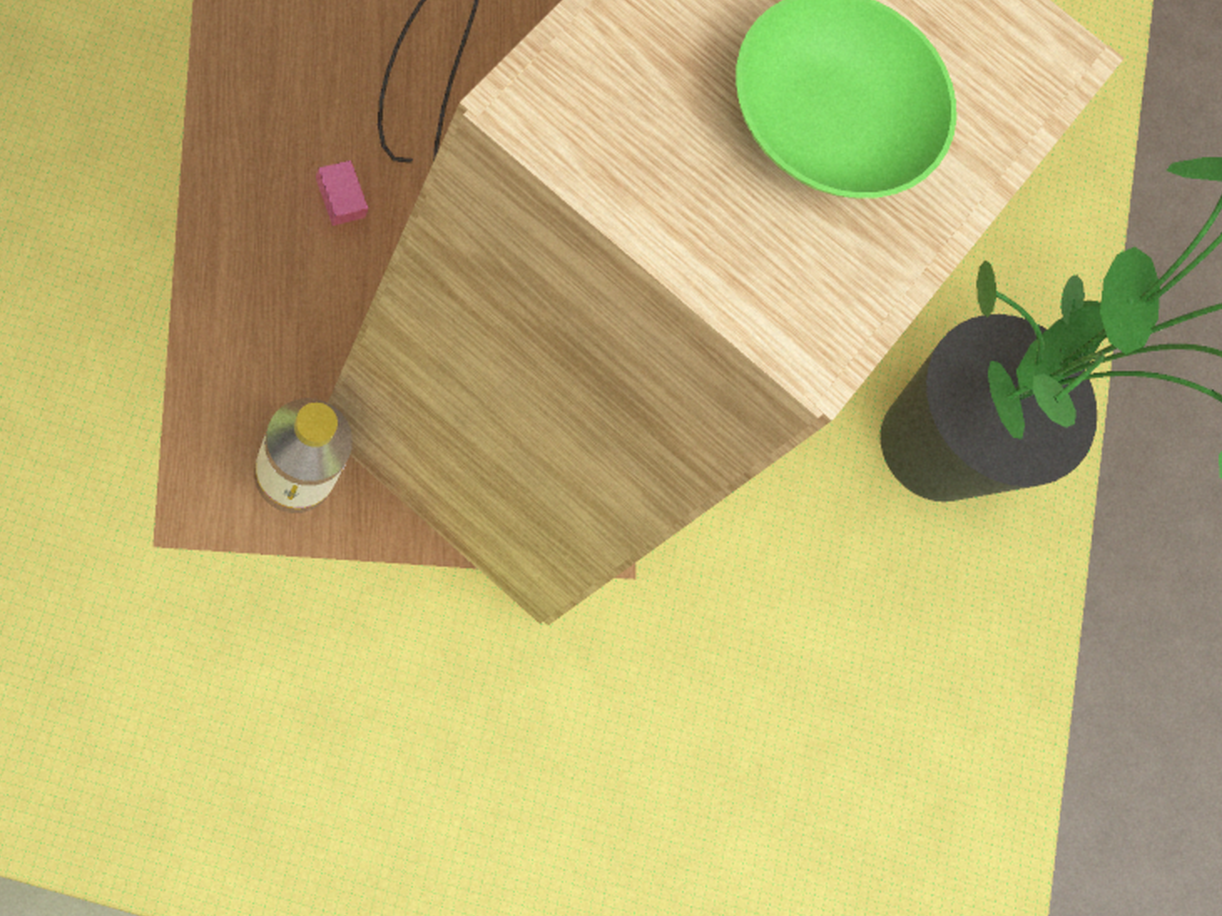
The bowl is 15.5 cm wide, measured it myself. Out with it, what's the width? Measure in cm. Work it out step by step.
Actual size = 15.5 cm (your figure)
So the width is 15.5 cm.
